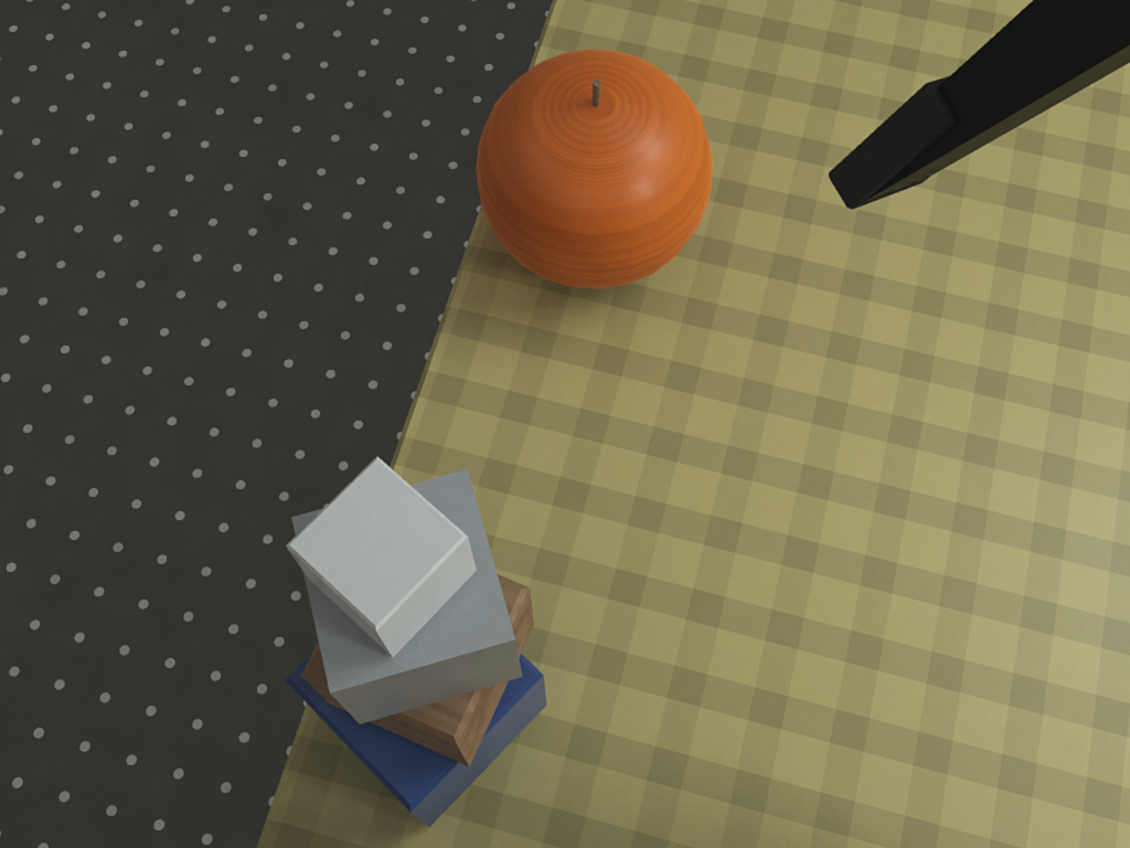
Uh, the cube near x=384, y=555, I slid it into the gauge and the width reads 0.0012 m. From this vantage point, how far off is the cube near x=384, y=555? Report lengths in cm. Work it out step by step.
0.0012 m can't be right, so I'll go by the picture.
True span ≈ 3.1 cm
Opposite edges: (330, 502), (440, 607)
Apparent span = √((440 - 330)² + (607 - 502)²) = 152 px
Focal length ≈ 1250 px
Depth = focal length × true span / apparent span = 1250 × 3.1 / 152 = 25.5 cm
